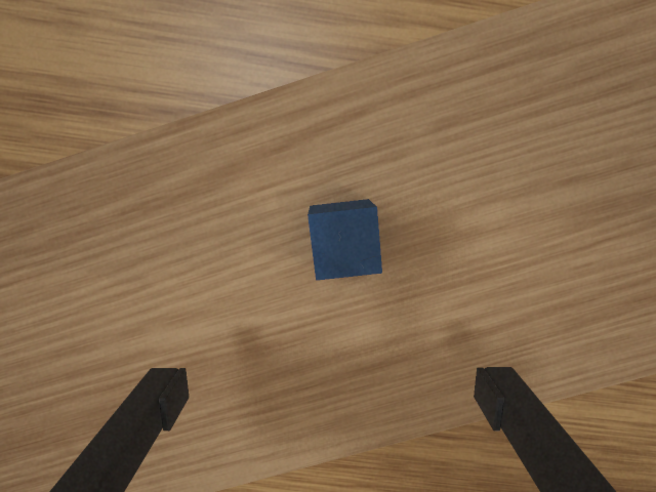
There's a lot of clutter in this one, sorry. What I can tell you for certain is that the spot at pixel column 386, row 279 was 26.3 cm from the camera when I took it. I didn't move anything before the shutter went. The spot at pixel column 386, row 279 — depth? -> 26.3 cm
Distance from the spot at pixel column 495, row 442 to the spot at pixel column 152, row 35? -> Around 38.4 cm
